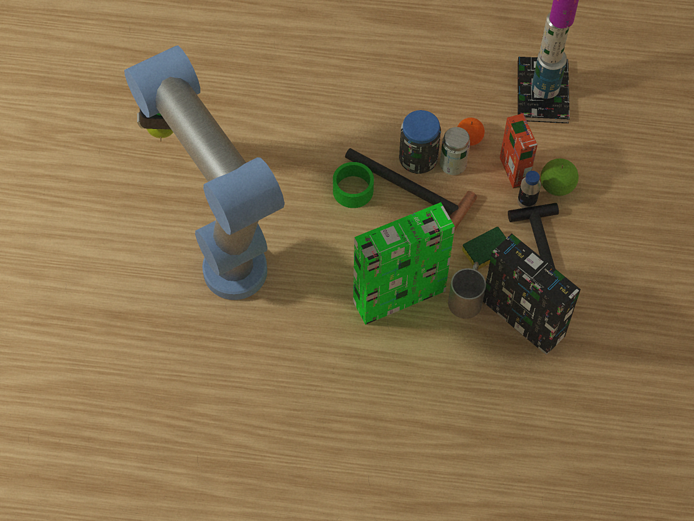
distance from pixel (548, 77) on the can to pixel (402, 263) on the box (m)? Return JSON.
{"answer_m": 0.65}
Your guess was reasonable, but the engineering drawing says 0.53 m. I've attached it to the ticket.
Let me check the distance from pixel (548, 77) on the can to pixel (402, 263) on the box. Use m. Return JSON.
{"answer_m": 0.53}
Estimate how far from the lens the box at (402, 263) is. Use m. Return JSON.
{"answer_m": 2.3}
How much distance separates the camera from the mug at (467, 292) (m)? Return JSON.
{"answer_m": 2.47}
